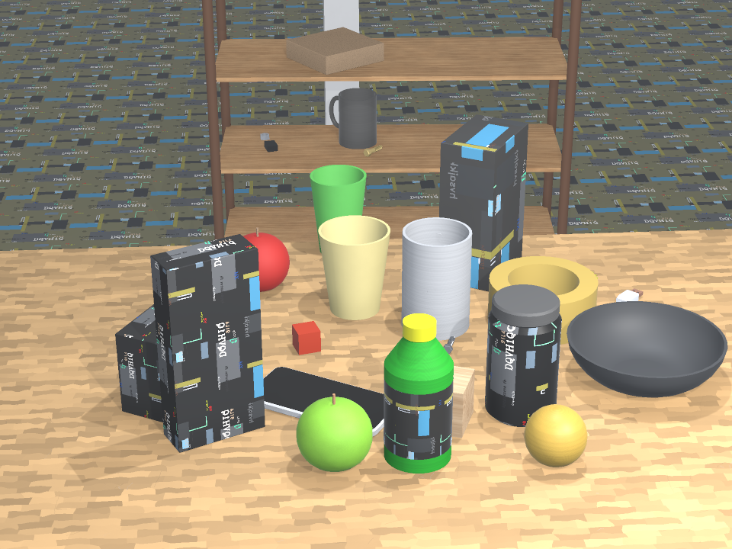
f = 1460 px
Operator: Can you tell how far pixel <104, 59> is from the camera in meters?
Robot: About 5.11 m
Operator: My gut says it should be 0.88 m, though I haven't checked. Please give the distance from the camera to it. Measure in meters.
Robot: About 5.11 m
